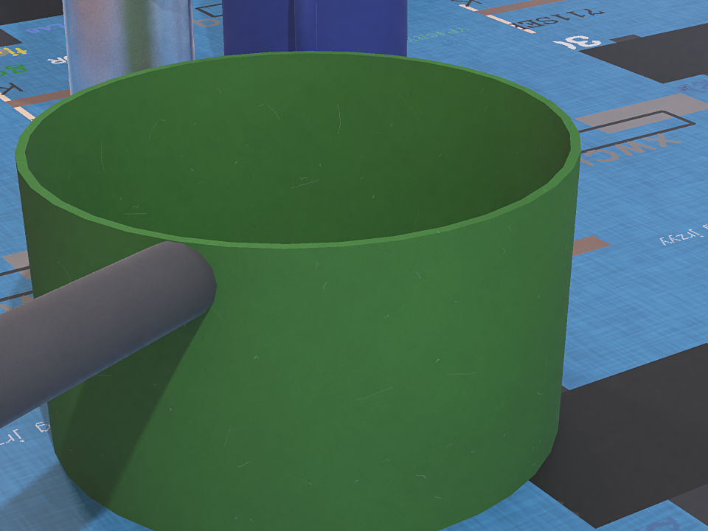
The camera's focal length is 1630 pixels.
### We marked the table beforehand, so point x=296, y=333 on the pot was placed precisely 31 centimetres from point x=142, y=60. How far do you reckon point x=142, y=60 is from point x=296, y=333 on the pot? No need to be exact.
31 centimetres, as you mentioned.

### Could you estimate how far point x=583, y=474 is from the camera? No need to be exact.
61 centimetres.

